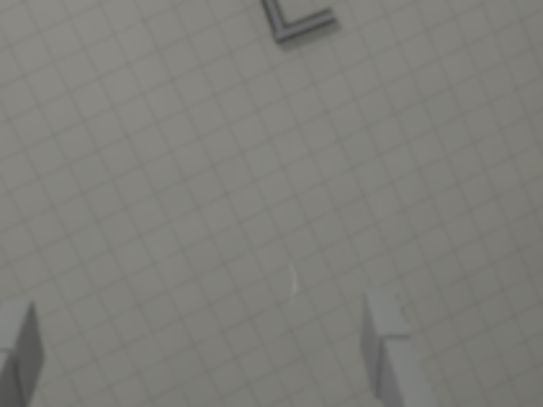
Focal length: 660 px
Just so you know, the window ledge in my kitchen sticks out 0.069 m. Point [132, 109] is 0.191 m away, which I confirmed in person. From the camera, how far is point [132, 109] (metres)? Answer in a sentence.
The distance from the camera to point [132, 109] is 0.191 metres.
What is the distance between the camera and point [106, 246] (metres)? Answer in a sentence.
The distance between the lens and point [106, 246] is 0.198 metres.
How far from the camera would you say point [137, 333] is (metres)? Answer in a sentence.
Point [137, 333] has a depth from the camera of 0.206 metres.
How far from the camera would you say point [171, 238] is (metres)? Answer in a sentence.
Seen from the camera, point [171, 238] lies at a depth of 0.201 metres.
